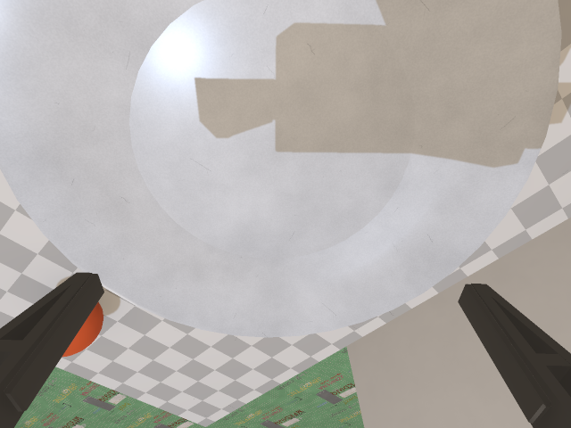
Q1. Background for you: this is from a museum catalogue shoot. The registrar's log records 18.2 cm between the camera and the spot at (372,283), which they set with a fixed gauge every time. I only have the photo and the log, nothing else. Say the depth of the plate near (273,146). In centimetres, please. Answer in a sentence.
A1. The depth is 14.7 cm.

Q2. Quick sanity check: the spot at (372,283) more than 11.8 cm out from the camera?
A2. yes

